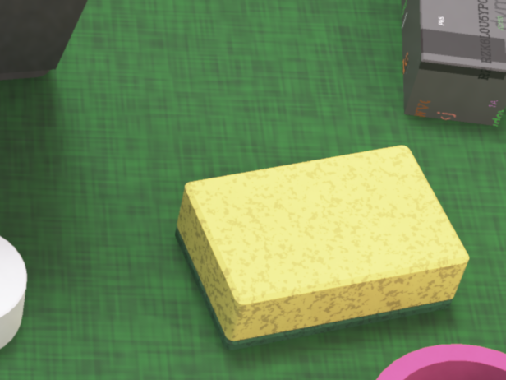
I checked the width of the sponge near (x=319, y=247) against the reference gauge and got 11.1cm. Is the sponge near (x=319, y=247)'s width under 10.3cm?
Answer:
no
